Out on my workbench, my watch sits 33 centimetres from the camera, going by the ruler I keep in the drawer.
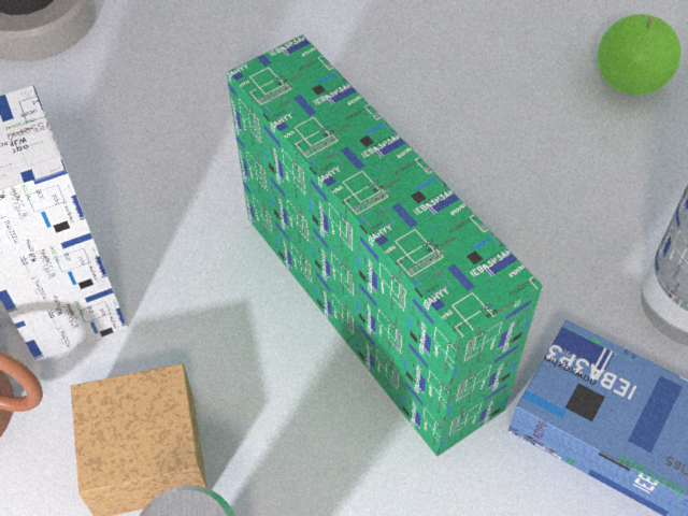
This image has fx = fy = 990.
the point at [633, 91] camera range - 80.4 centimetres.
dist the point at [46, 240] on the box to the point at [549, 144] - 40.9 centimetres.
